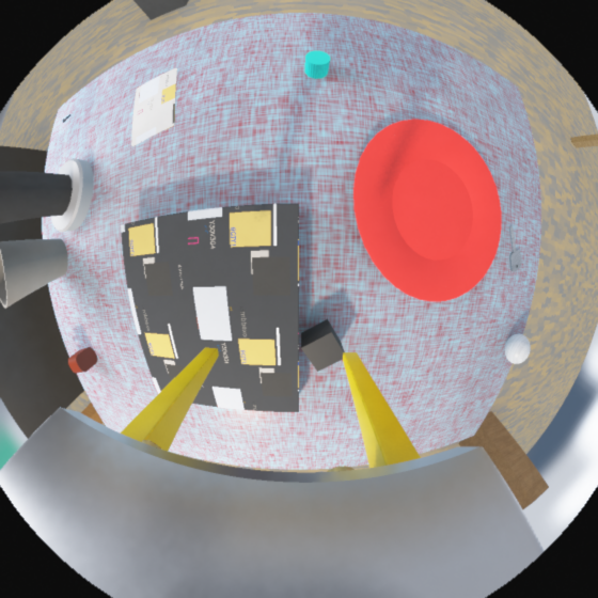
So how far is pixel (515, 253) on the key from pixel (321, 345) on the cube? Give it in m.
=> 0.25
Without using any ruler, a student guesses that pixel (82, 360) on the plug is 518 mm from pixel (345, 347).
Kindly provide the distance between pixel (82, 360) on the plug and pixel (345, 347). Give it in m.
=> 0.332
